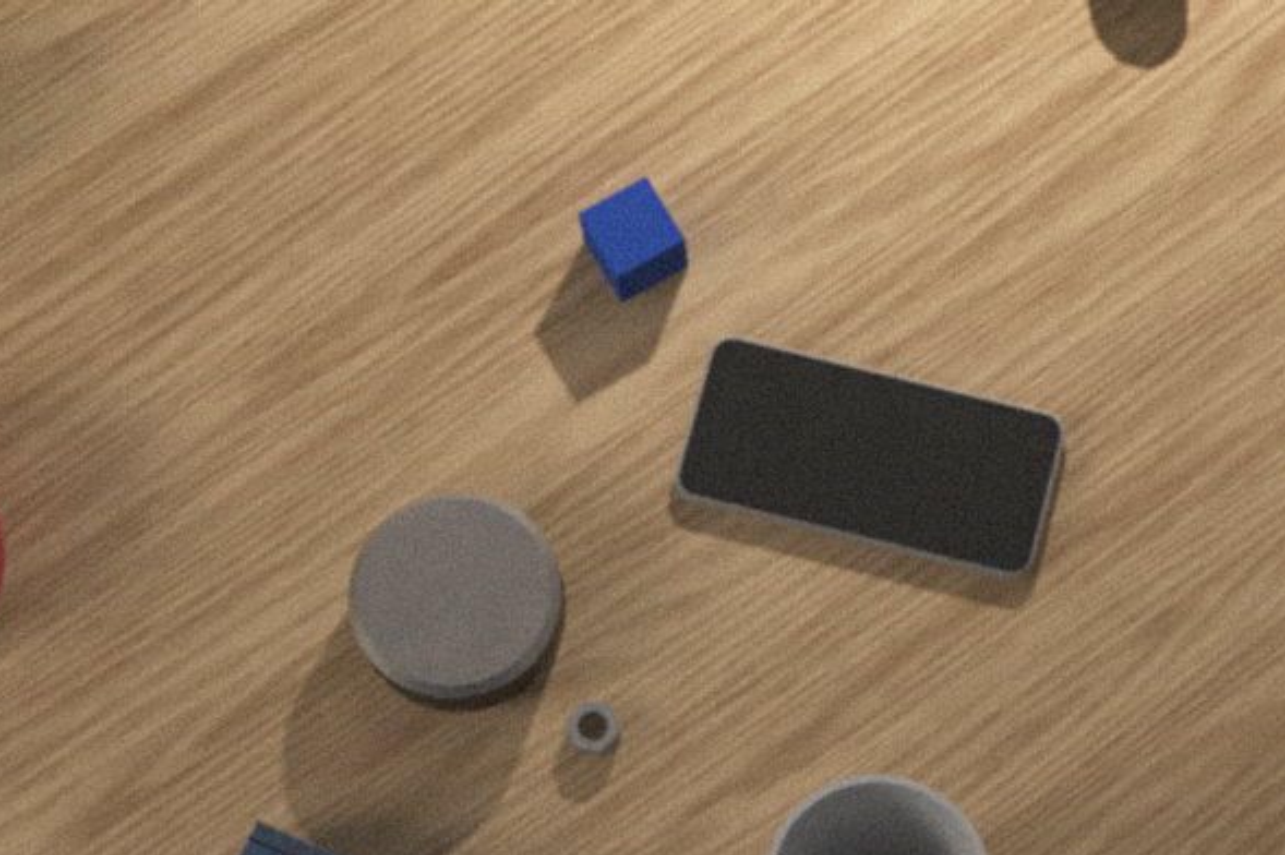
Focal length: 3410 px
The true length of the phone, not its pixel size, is 0.15 m.
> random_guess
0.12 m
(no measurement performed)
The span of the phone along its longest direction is 0.15 m.
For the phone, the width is 0.07 m.
